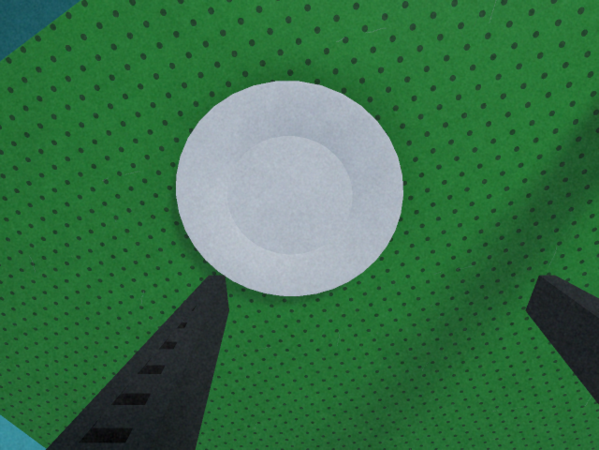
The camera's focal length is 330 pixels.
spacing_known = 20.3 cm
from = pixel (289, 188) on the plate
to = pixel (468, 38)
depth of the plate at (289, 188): 33.1 cm
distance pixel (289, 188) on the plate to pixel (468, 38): 20.3 cm
